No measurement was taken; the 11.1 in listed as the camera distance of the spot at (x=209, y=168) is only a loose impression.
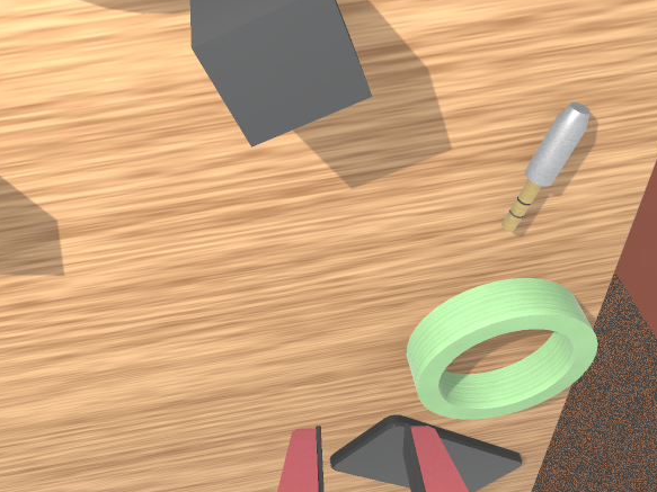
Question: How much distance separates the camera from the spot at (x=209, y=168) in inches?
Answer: 9.9 in

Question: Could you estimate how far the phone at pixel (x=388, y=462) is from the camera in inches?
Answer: 17.6 in

